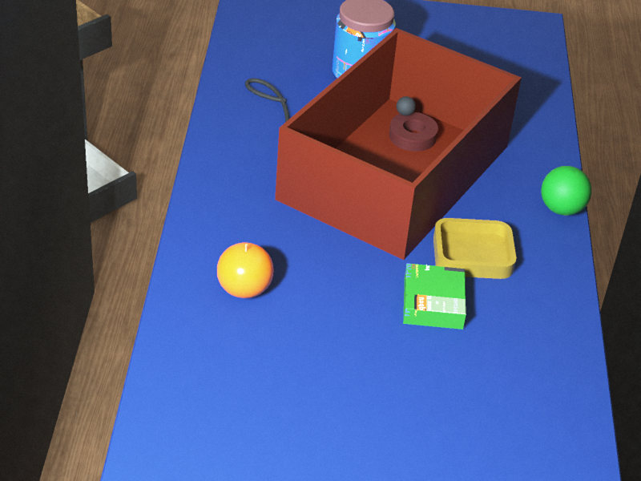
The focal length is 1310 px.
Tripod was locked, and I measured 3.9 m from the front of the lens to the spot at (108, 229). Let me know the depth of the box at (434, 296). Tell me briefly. The camera is 2.21 m from the box at (434, 296).
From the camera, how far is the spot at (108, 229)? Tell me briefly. 3.9 m from the camera.
